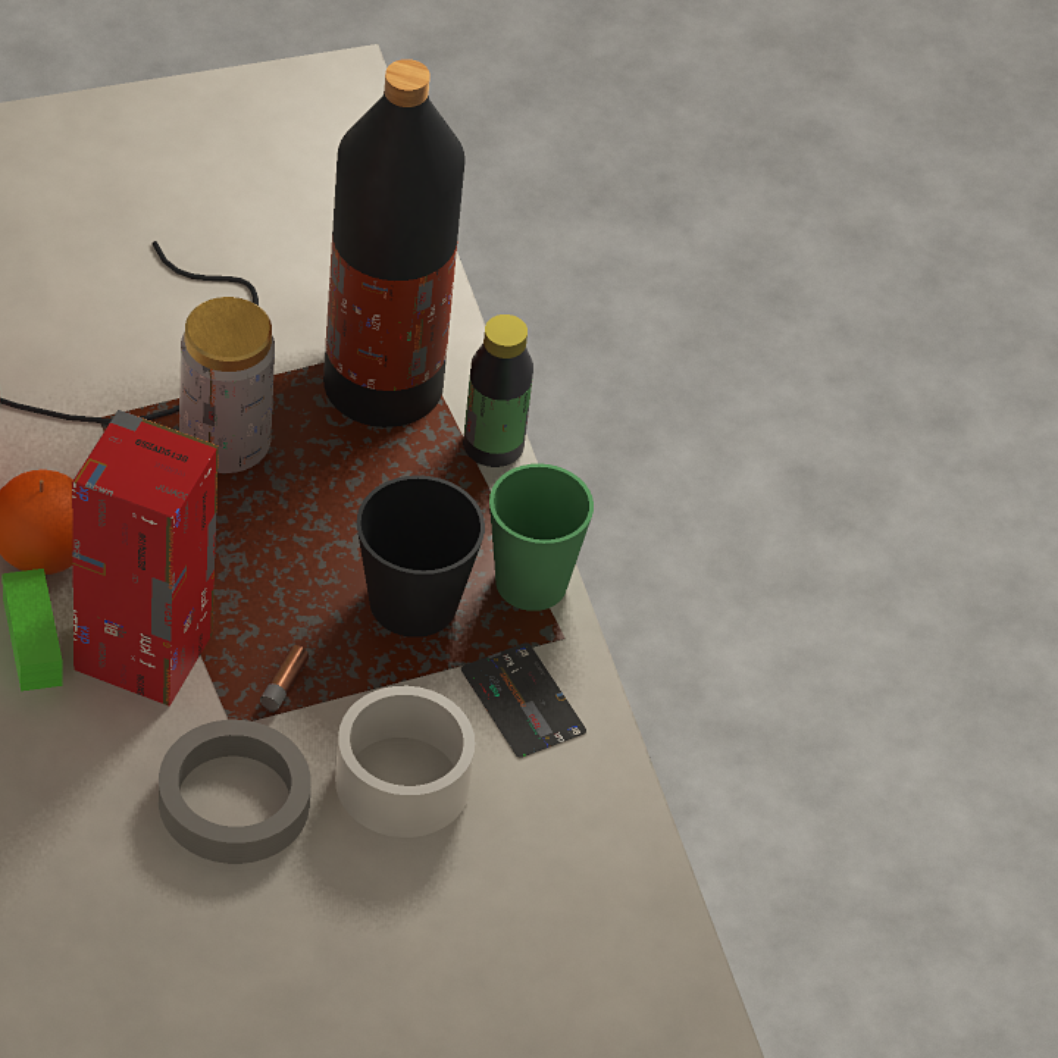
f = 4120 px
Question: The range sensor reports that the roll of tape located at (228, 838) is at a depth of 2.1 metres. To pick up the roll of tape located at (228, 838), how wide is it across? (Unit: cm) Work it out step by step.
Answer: Depth ≈ 210.0 cm (your figure)
Edge pixels: (159, 792), (310, 792)
Apparent span = 310 - 159 = 151 px
Real span = depth · apparent span / focal length = 210.0 · 151 / 4120 = 7.7 cm
